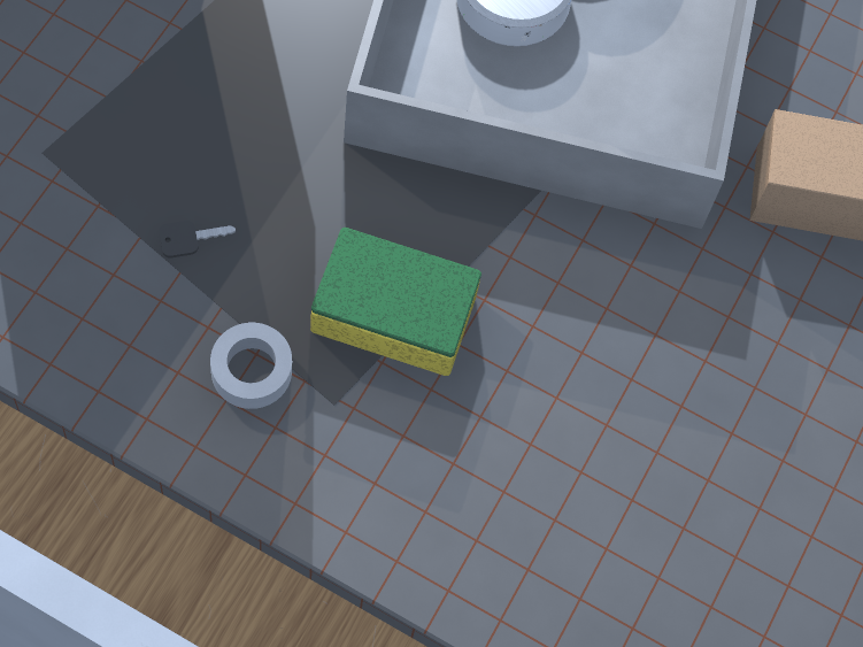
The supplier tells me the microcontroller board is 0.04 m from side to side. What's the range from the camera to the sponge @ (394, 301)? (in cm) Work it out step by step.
Actual size ≈ 9.9 cm
Edge pixels: (323, 277), (466, 324)
Size in pixels = sqrt((466 - 323)^2 + (324 - 277)^2) = 151 px
Focal length ≈ 1940 px
Distance = focal length * actual size / size in pixels = 1940 * 9.9 / 151 = 127.2 cm
